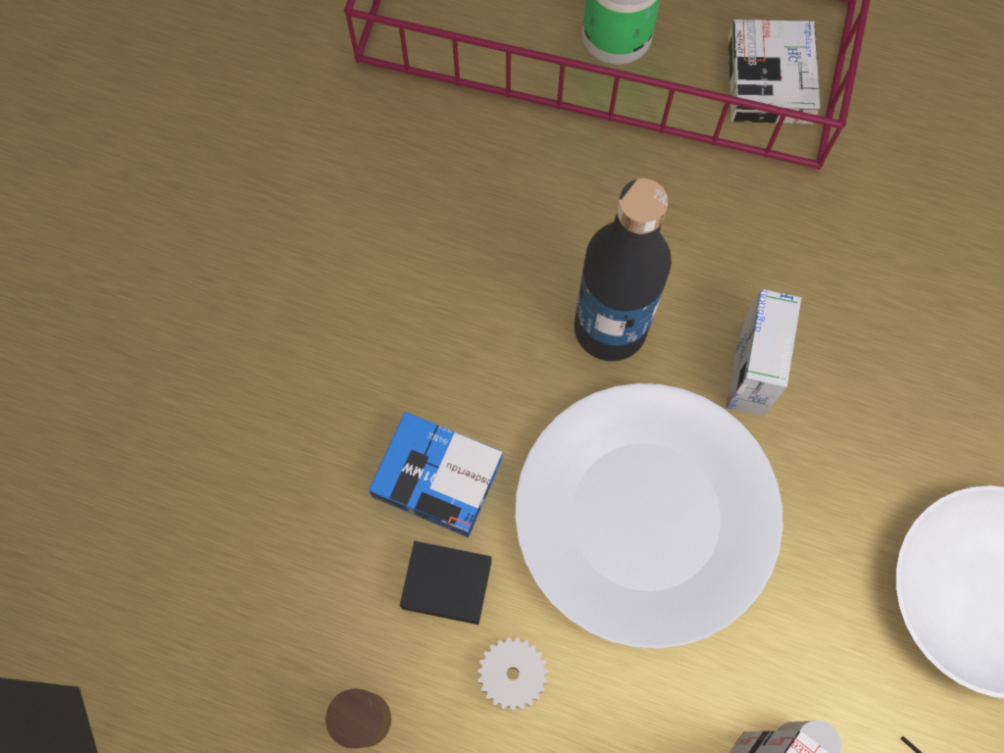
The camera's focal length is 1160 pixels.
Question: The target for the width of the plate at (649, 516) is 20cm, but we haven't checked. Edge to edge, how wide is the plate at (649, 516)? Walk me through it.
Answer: Distance ≈ 87.2 cm
Edge pixels: (516, 515), (781, 515)
Span in pixels = 781 - 516 = 265 px
Physical span = distance * span in pixels / focal length = 87.2 * 265 / 1160 = 19.9 cm
